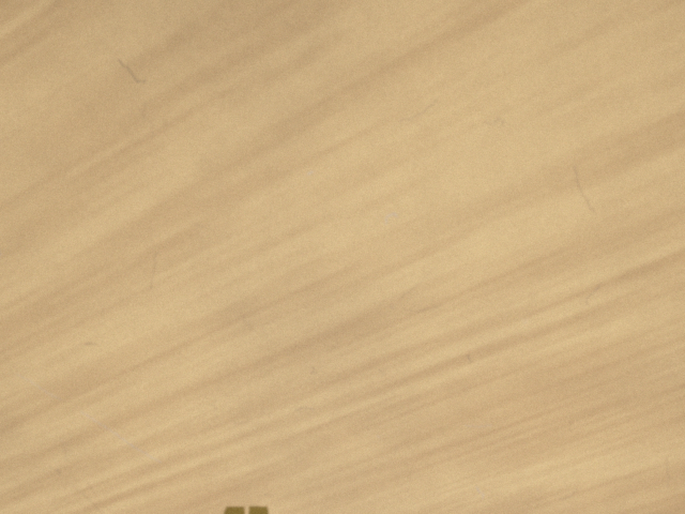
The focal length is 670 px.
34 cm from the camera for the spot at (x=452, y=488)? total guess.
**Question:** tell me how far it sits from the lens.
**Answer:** Roughly 17.7 cm.

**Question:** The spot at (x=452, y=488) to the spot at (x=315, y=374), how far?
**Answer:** Roughly 5.4 cm.

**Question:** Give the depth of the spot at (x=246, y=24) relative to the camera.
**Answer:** Roughly 11.2 cm.

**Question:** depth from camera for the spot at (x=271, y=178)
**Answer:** Roughly 12.7 cm.

